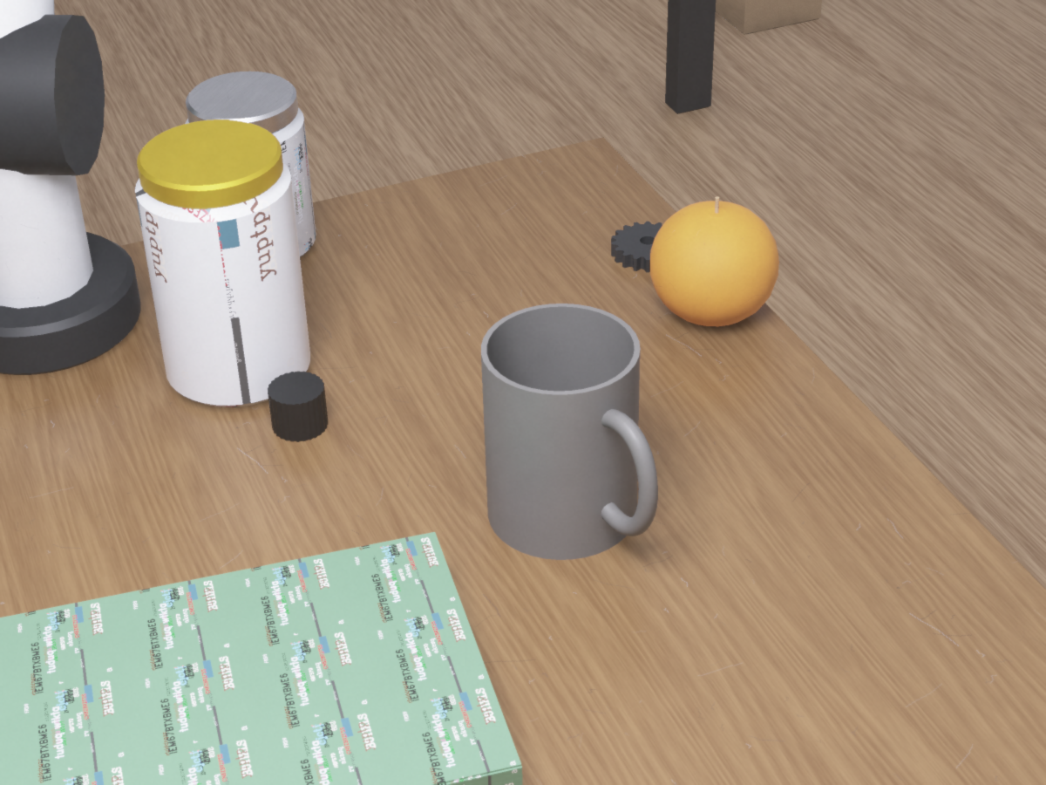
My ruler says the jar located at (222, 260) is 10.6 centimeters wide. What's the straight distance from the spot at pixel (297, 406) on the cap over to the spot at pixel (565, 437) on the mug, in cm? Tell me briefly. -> It comes to 24 centimeters.
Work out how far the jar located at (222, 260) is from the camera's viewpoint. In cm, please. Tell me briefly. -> The camera is 125.2 centimeters from the jar located at (222, 260).
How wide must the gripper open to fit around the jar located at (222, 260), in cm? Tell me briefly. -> 10.6 centimeters
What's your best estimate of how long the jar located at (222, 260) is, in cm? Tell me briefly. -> 20.7 centimeters.
